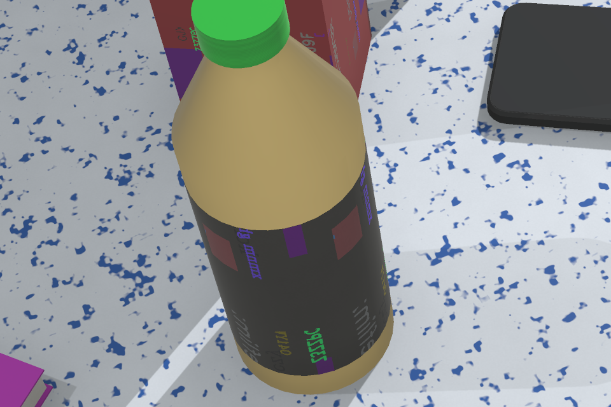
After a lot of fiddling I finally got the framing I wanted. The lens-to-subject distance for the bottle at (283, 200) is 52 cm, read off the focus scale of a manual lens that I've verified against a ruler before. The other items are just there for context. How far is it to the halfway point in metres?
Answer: 0.26 meters
